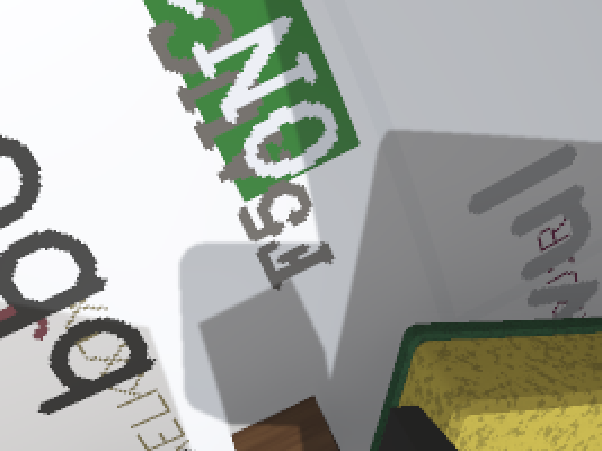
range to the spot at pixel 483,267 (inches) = 7
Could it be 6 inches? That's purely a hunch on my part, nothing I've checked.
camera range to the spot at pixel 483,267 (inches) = 7
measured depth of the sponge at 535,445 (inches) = 7
